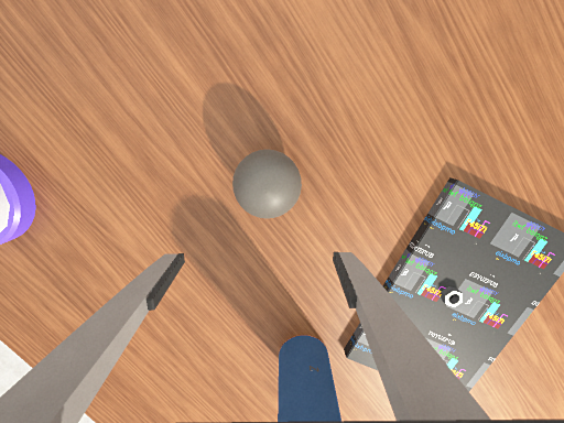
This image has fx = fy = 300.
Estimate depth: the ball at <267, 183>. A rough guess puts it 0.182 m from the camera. 0.222 m
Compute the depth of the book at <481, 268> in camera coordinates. 0.288 m
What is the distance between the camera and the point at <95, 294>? 0.31 m
